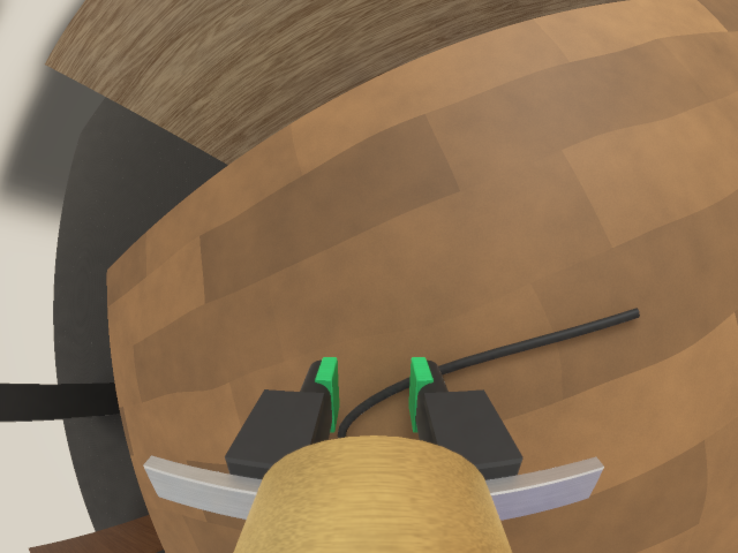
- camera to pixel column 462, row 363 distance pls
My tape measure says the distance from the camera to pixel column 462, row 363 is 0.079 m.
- 0.079 m
